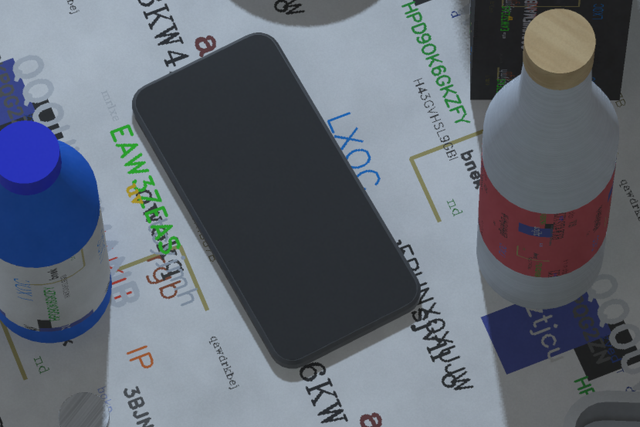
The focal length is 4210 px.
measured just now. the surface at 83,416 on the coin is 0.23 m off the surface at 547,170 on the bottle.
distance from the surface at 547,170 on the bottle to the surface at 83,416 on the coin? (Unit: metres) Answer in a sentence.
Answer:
You said it's 0.23 m.
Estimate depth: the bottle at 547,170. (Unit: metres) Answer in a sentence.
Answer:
That's 1.59 m.
